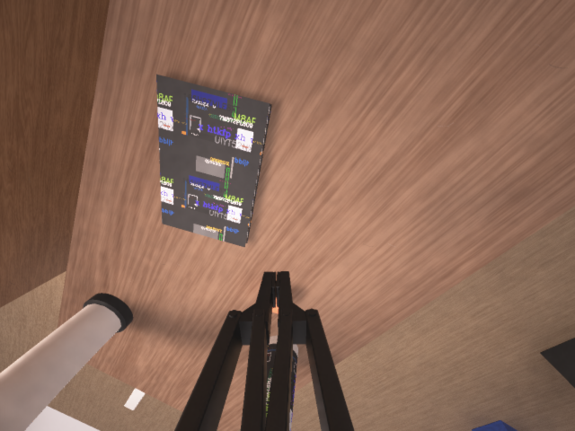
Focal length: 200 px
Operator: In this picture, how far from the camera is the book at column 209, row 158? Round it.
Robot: 24 centimeters
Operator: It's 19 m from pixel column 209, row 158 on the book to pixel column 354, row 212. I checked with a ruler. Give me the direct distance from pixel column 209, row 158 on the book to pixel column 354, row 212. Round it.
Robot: It looks closer to 19 centimeters, so I'd double-check that 19 m.
